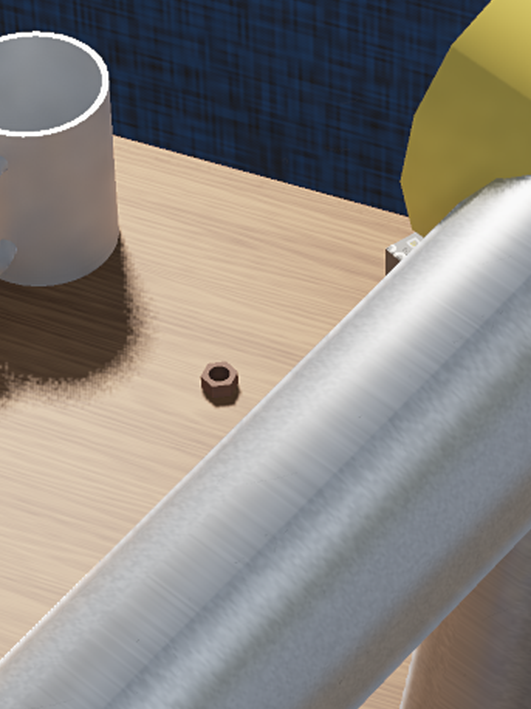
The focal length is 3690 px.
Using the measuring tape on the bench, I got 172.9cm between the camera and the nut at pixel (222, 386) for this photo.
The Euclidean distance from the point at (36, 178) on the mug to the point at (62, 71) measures 7cm.
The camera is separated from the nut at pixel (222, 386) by 172.9cm.
